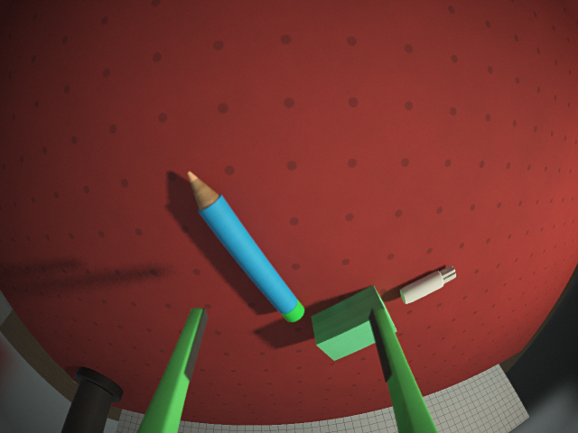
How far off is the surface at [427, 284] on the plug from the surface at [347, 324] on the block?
Approx. 7.9 centimetres

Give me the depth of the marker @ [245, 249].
Approx. 15.5 centimetres

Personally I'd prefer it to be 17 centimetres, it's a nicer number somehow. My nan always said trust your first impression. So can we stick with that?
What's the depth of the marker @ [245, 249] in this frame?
Approx. 15.5 centimetres

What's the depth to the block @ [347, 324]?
Approx. 18.2 centimetres

